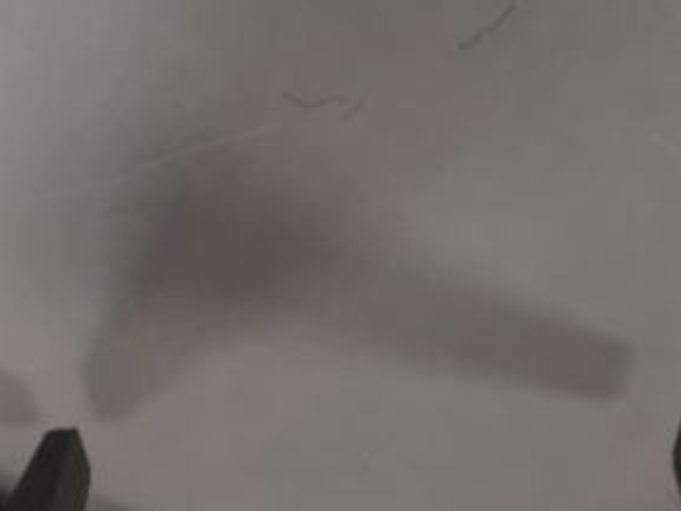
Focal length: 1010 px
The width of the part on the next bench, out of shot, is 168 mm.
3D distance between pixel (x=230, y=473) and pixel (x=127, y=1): 67 mm
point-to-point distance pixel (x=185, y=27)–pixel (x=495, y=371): 55 mm
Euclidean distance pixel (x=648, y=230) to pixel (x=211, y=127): 45 mm
